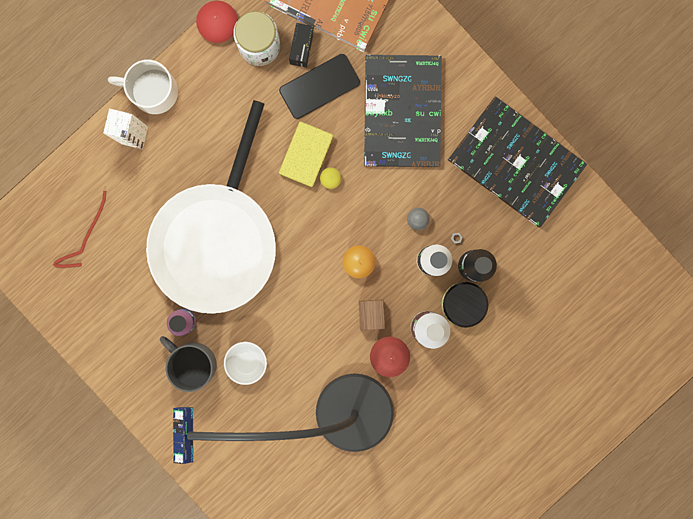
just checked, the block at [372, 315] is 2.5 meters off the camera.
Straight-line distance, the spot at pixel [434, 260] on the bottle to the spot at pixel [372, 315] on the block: 0.2 meters.
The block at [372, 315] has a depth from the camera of 2.5 meters.
